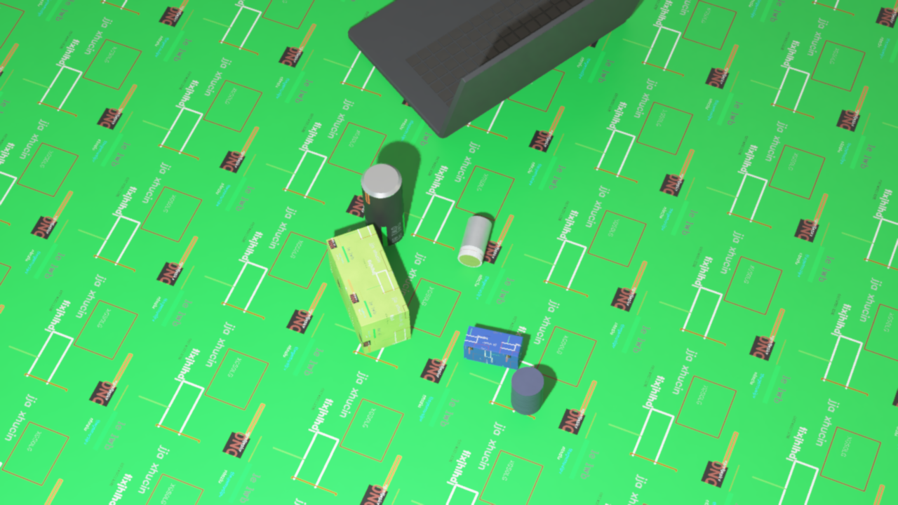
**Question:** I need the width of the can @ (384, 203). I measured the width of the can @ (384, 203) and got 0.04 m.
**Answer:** 0.04 m

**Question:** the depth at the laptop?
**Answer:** 2.15 m

